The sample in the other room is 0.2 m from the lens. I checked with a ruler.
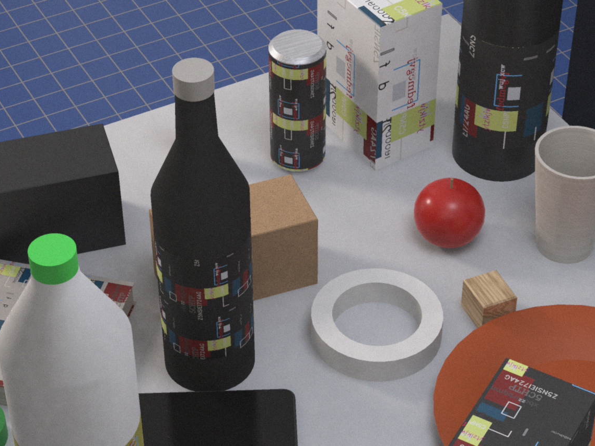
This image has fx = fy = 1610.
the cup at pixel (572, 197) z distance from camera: 1.4 m
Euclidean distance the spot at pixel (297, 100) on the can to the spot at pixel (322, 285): 0.2 m
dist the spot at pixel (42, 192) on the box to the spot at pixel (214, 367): 0.2 m
